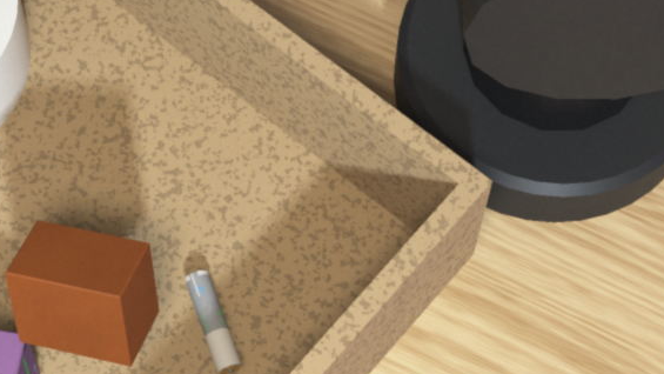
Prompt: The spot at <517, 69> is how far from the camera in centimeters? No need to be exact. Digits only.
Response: 71

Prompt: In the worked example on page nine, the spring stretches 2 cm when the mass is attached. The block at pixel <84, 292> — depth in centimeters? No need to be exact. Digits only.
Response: 69

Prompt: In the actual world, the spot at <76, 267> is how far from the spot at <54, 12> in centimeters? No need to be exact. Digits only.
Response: 18

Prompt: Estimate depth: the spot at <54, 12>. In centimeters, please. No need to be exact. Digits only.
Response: 85

